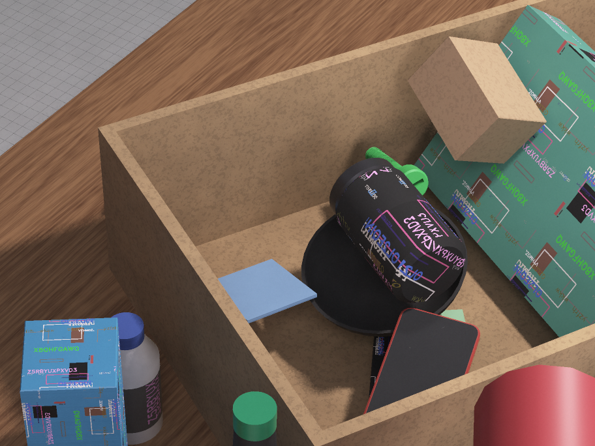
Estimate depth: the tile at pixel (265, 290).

1.433 m

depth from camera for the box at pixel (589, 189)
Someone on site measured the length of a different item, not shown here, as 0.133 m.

1.446 m

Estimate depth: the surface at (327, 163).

1.574 m

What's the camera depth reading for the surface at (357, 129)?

1.565 m

